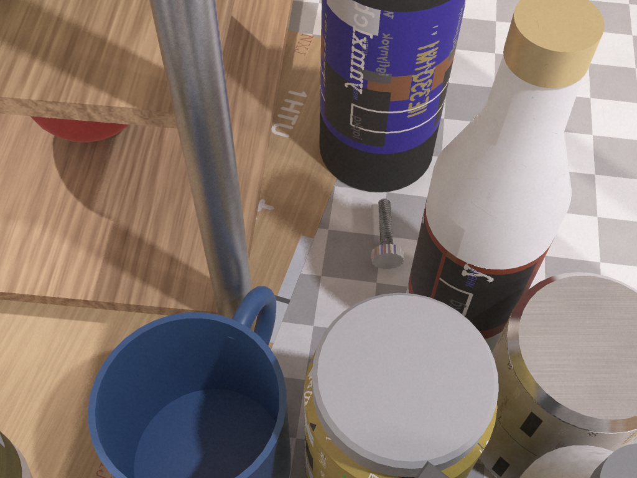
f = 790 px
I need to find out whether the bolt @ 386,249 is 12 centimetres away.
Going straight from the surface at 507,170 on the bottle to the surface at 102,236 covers 26.6 centimetres.
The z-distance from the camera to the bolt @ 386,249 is 46.5 centimetres.
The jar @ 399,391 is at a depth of 29.5 centimetres.
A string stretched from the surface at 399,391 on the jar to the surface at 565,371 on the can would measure 7.9 centimetres.
